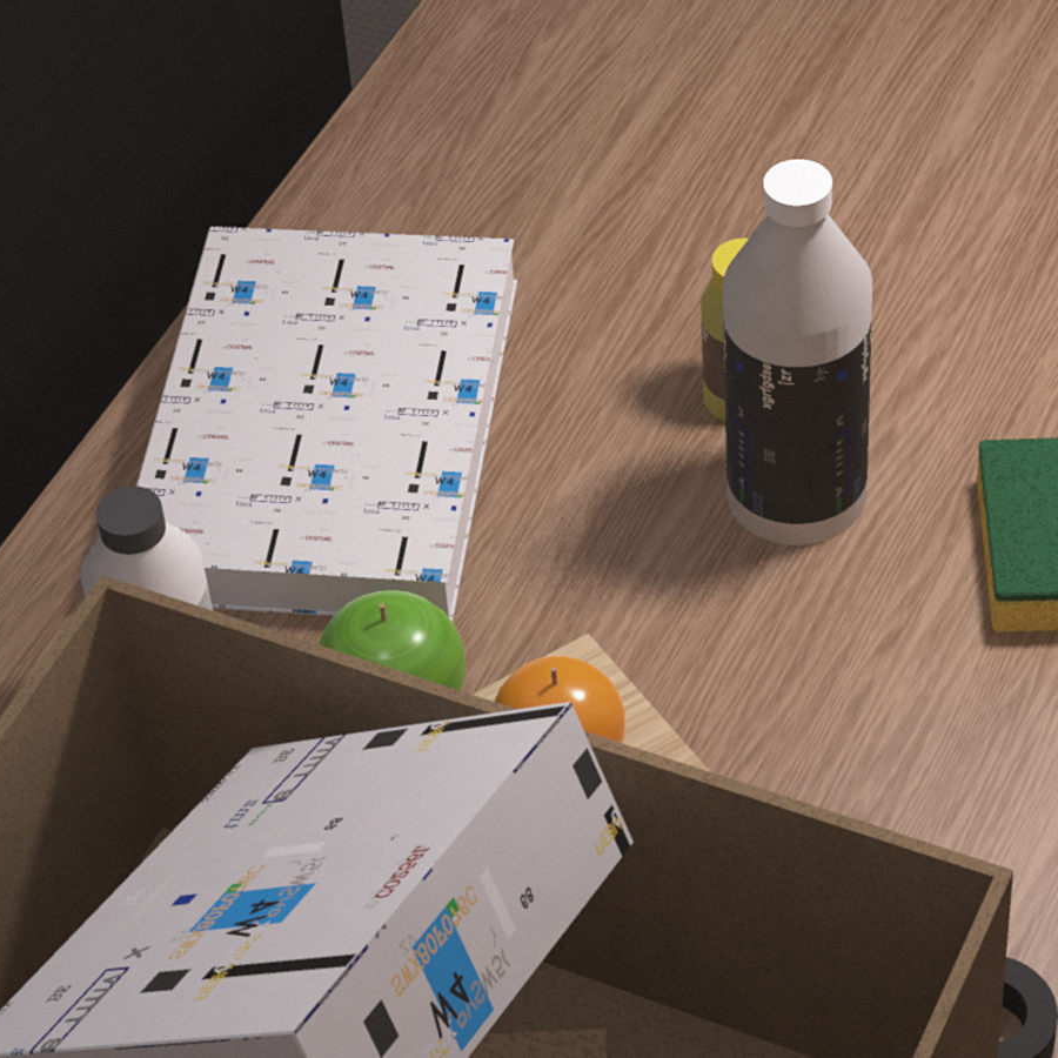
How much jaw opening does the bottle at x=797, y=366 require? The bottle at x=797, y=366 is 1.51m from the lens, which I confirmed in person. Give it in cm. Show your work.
Depth = 151.0 cm (as stated)
Opposite edges: (724, 352), (870, 352)
Apparent size = 870 - 724 = 146 px
Focal length: about 3280 px
Physical size = depth * apparent size / focal length = 151.0 * 146 / 3280 = 6.7 cm
